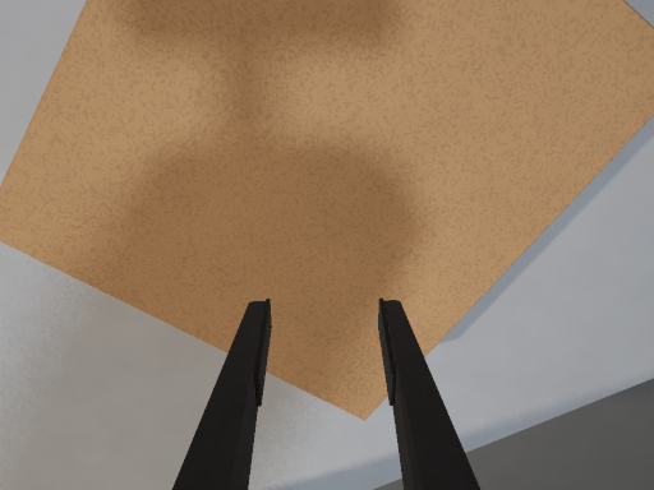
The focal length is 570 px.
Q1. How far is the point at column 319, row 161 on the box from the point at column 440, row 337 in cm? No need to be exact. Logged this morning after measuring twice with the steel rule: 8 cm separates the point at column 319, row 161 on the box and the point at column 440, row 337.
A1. 8

